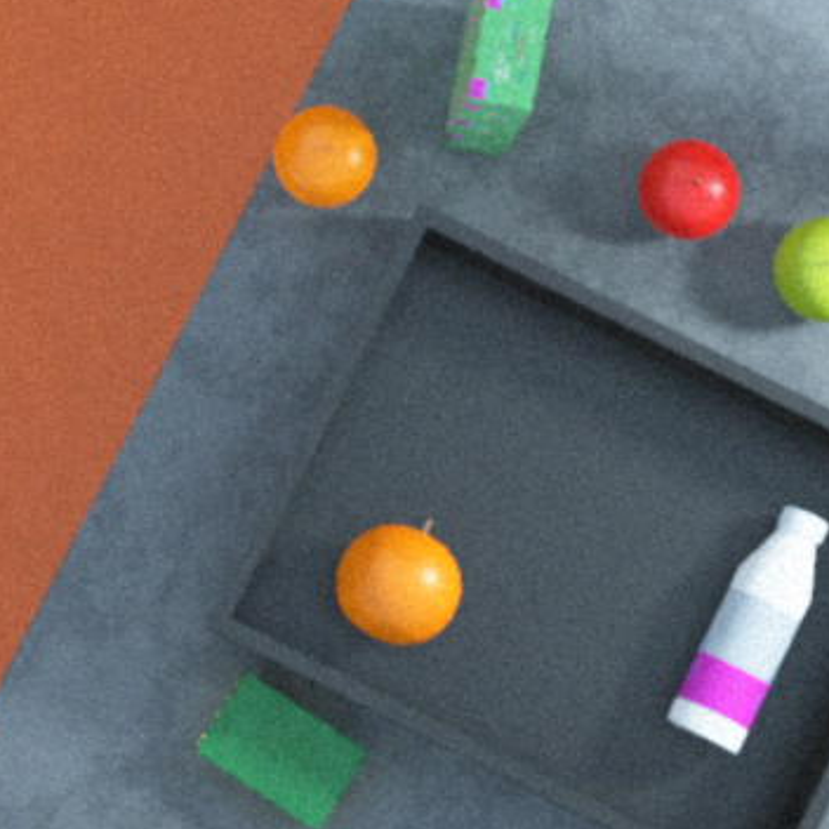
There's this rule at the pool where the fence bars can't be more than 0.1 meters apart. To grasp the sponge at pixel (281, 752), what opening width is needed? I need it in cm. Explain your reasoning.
Distance from the camera ≈ 203.9 cm
Edge pixels: (256, 789), (307, 713)
Size in the image = √((307 - 256)² + (789 - 713)²) = 92 px
Focal length ≈ 3200 px
Physical size = distance from the camera · size in the image / focal length = 203.9 · 92 / 3200 = 5.9 cm
